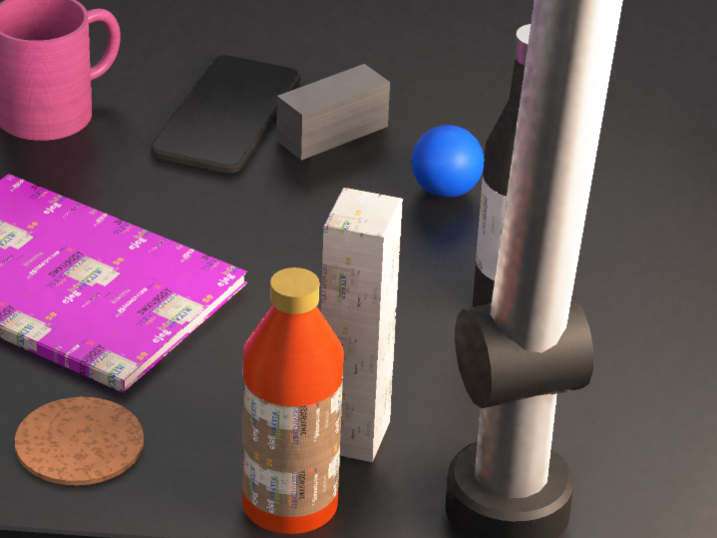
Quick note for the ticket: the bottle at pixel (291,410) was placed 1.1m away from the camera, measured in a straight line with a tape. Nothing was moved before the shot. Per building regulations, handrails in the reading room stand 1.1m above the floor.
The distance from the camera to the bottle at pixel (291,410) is 1.1m.
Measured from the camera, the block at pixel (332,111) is 1.4m away.
